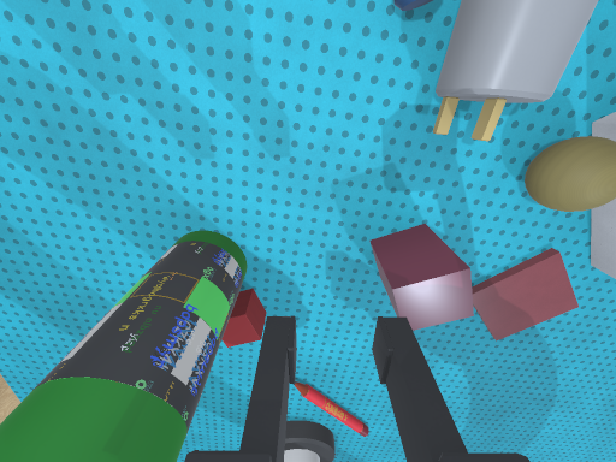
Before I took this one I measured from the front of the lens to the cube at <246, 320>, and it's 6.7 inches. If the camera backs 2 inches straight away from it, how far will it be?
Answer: 8.7 inches.
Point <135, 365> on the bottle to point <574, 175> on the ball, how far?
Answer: 8.2 inches.
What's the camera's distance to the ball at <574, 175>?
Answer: 4.6 inches.
